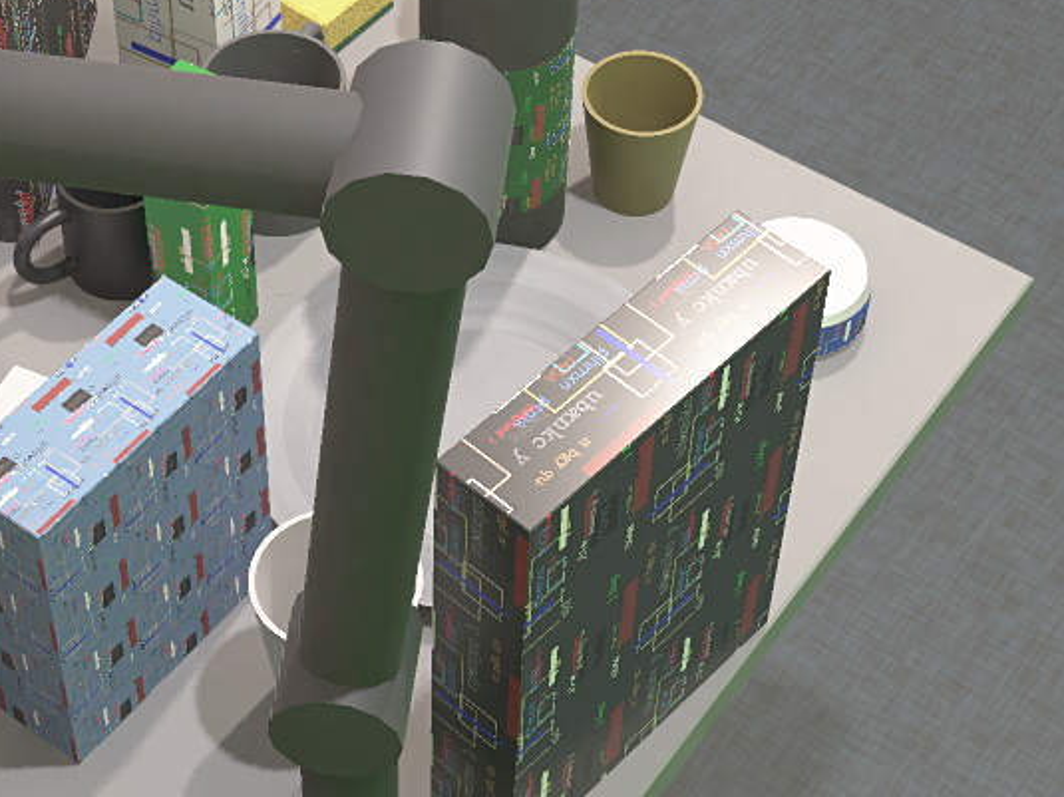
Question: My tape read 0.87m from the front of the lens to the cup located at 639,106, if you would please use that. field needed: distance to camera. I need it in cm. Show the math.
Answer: Depth = 87.0 cm (as stated)
So the depth is 87.0 cm.
